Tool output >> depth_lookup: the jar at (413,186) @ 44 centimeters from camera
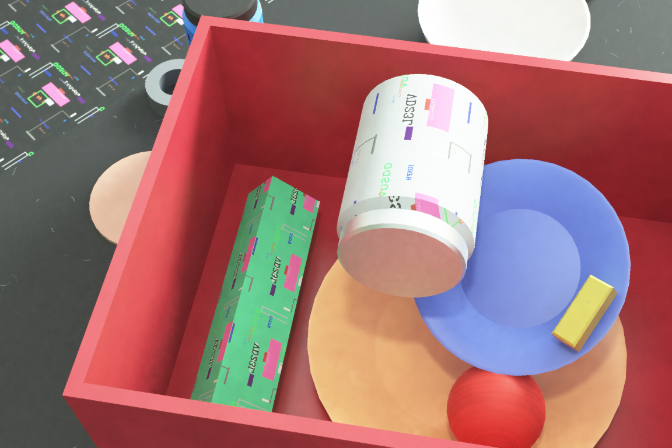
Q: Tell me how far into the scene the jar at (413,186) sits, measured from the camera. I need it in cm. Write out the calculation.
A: Distance = 44.0 cm (your figure)
Answer: 44.0 cm
